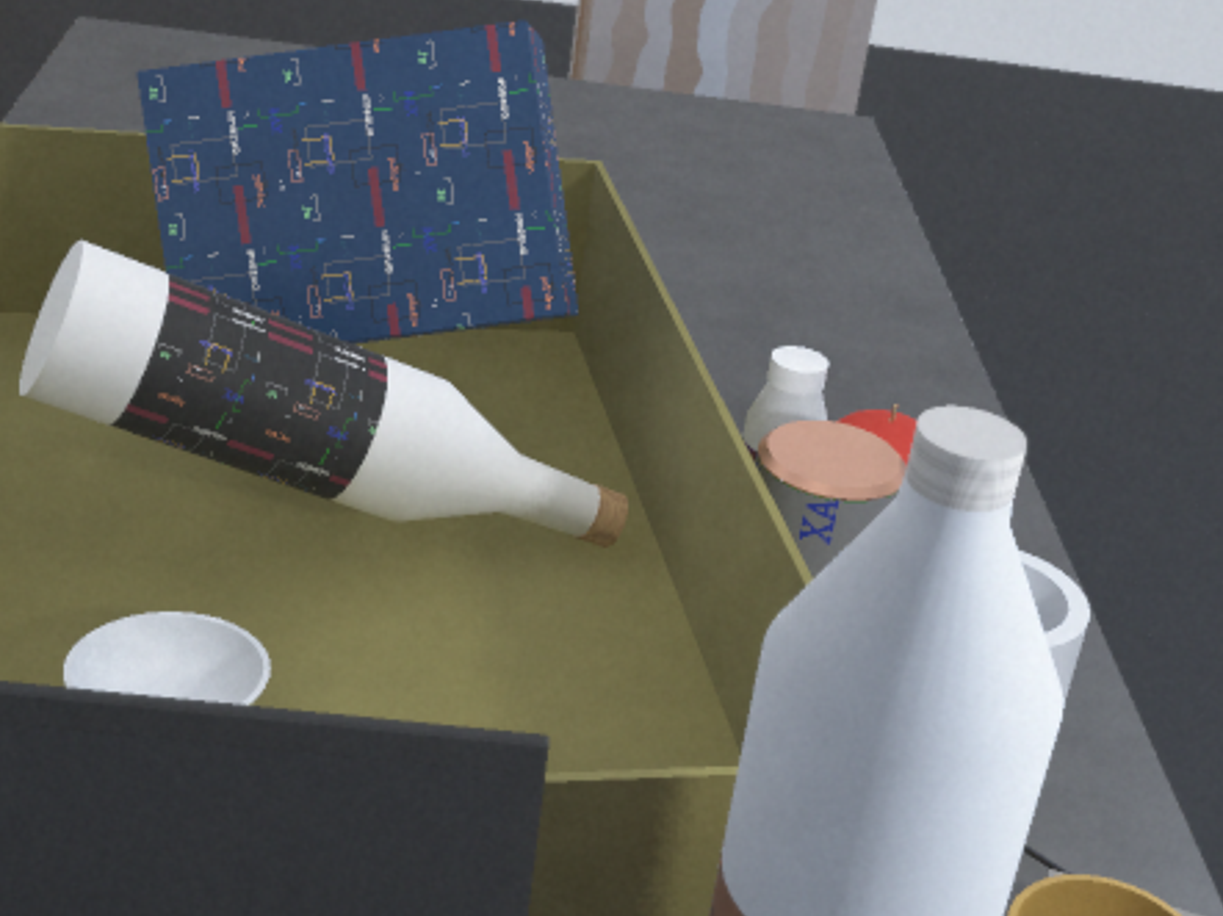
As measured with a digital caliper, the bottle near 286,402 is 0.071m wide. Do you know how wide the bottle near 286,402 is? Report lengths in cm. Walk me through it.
Physical span = 7.1 cm, as given
There's nothing to calculate: the width is 7.1 cm.
